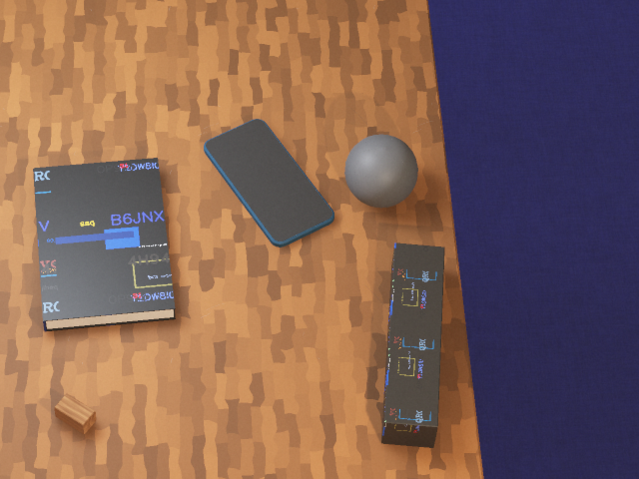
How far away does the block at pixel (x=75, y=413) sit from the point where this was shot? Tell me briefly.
1.58 m.
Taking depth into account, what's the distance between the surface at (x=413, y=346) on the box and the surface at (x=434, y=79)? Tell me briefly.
Roughly 0.35 m.
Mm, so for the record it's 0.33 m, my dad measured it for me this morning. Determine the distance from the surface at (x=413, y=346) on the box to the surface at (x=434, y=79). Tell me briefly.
Straight line: 0.33 m.
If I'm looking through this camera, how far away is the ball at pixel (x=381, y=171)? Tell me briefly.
Depth: 1.6 m.
